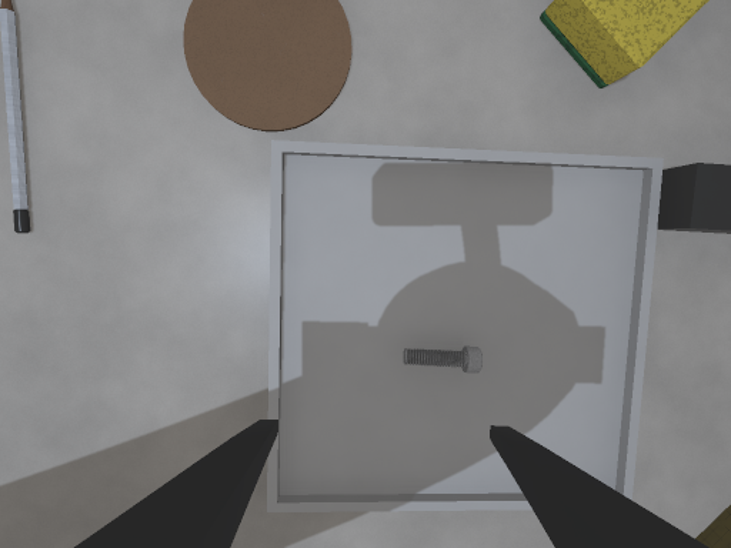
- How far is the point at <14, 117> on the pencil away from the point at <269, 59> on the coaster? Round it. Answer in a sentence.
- The point at <14, 117> on the pencil and the point at <269, 59> on the coaster are 0.14 metres apart.
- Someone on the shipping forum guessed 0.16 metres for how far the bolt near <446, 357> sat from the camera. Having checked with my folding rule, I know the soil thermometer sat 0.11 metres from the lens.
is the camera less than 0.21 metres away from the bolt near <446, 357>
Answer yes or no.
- No
